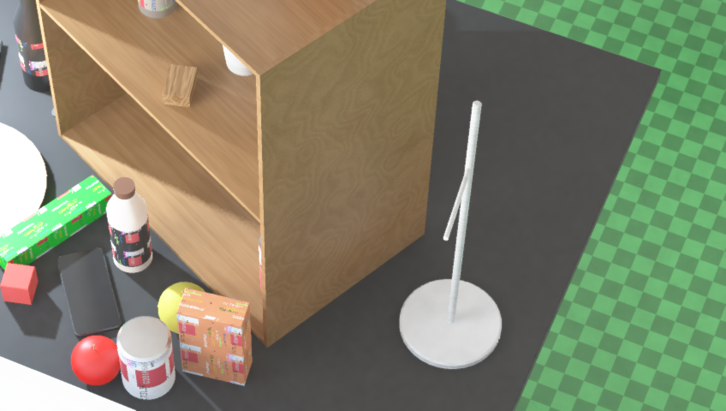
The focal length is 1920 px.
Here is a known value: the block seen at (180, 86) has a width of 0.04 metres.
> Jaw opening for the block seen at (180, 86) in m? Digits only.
0.04
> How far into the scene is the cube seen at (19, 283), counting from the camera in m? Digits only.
2.75
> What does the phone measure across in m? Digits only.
0.07
